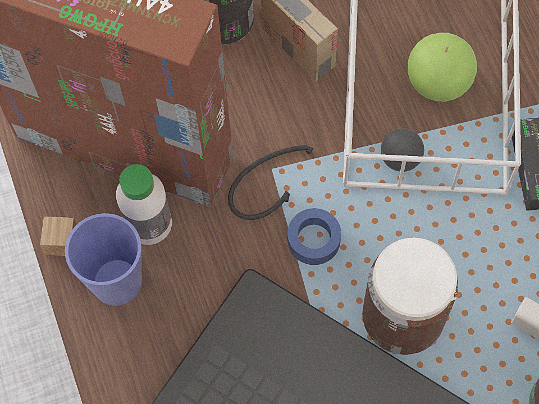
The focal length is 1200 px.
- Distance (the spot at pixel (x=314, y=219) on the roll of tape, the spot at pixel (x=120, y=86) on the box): 25.9cm
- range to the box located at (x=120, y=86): 99.9cm
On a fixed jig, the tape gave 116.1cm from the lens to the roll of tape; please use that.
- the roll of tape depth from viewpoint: 116.1cm
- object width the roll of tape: 5.1cm
